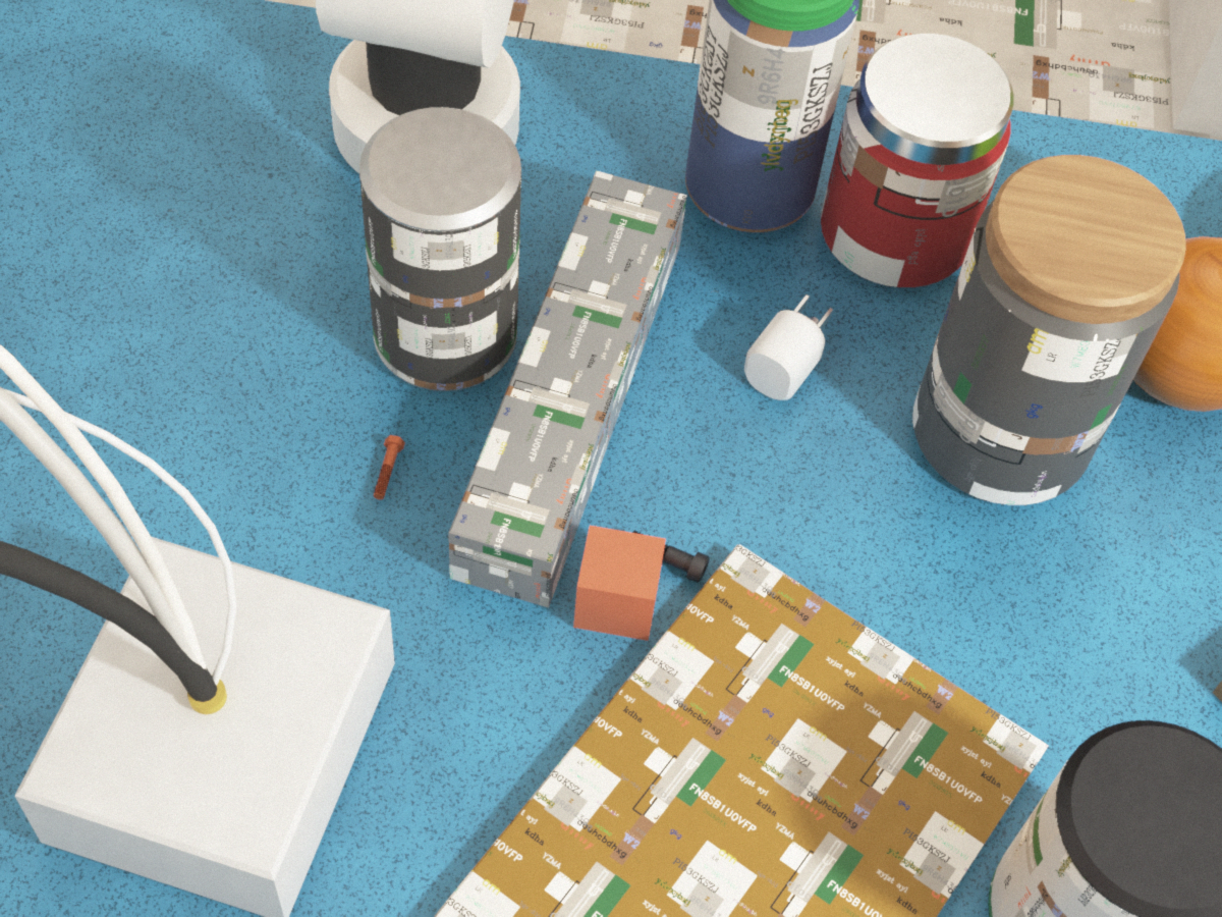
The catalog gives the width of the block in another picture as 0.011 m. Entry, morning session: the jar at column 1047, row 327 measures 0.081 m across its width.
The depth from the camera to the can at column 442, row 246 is 0.751 m.
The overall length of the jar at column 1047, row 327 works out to 0.161 m.
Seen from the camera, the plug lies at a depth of 0.827 m.
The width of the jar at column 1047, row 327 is 0.081 m.
